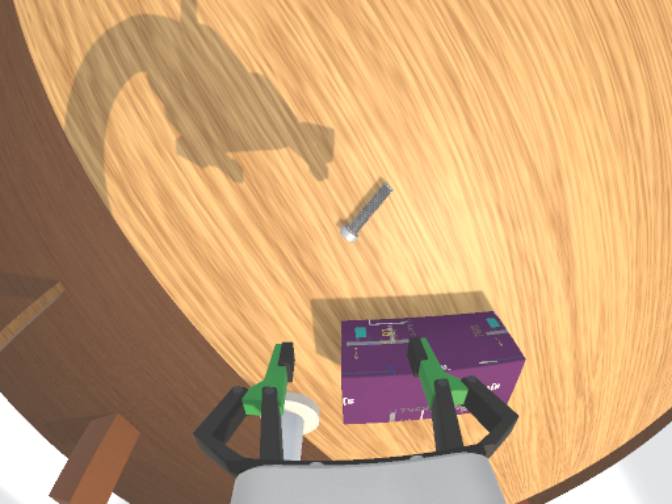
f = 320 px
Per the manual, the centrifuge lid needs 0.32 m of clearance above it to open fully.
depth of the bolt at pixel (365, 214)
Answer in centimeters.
30.4
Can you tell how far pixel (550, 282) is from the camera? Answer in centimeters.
35
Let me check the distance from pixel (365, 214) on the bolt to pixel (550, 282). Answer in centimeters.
26.5
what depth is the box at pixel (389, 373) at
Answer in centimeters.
28.8
